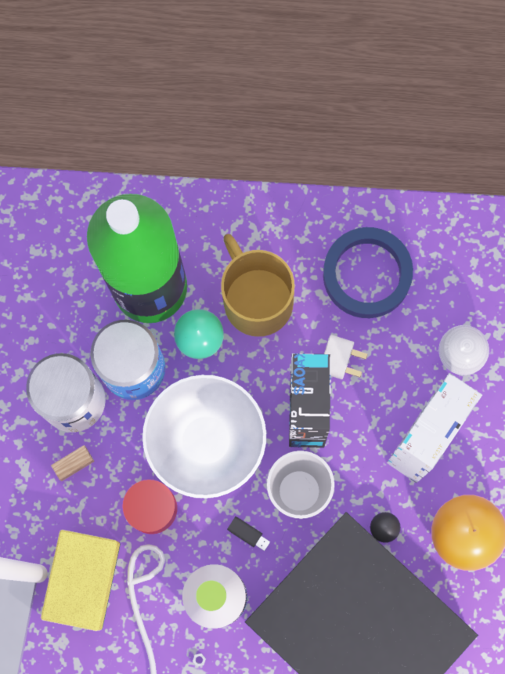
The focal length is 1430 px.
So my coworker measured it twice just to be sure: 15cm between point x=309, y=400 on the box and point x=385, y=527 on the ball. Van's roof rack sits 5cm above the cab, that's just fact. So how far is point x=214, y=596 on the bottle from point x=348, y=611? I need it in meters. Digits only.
0.14
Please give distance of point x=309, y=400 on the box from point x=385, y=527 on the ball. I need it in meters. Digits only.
0.15
